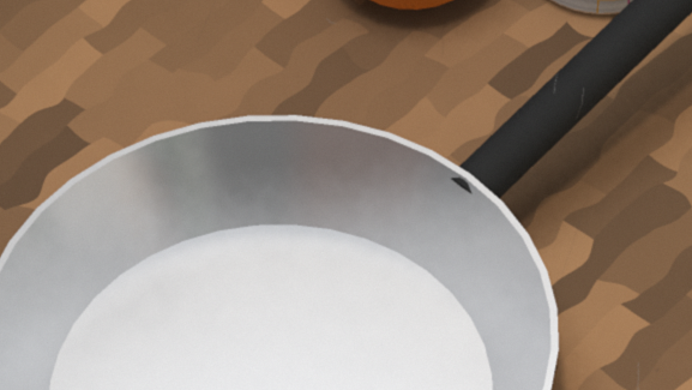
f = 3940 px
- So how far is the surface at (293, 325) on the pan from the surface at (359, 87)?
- 0.14 metres
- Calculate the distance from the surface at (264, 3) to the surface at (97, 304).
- 0.19 metres
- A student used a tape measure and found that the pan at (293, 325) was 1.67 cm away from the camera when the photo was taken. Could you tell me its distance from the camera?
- 1.67 cm can't be right. It looks like about 1.67 metres.
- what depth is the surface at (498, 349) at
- 1.65 metres
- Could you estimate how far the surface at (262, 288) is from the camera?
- 1.69 metres
